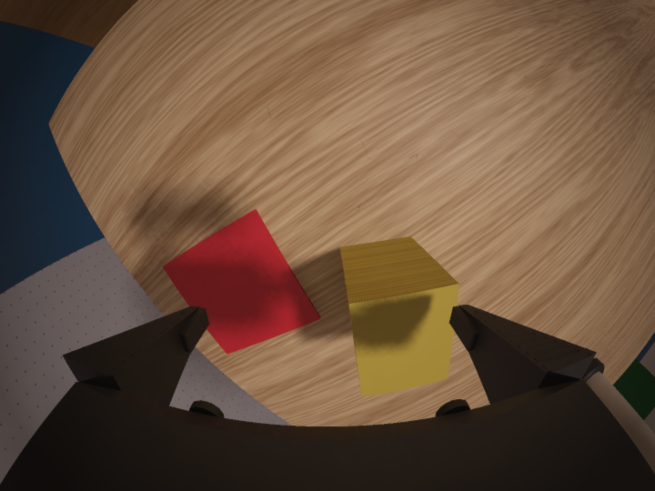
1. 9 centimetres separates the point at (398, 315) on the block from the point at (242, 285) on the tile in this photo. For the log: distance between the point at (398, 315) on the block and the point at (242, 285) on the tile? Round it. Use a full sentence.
The distance from the point at (398, 315) on the block to the point at (242, 285) on the tile is 9 centimetres.
